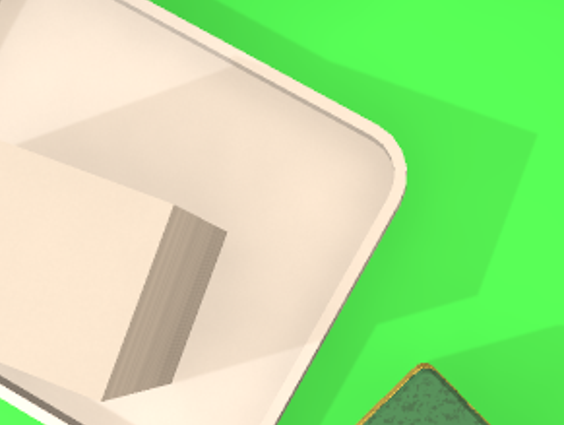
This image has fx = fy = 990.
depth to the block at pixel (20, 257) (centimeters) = 19.7
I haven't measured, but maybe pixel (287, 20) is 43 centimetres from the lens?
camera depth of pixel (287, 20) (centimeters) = 26
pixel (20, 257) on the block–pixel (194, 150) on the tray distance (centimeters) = 7
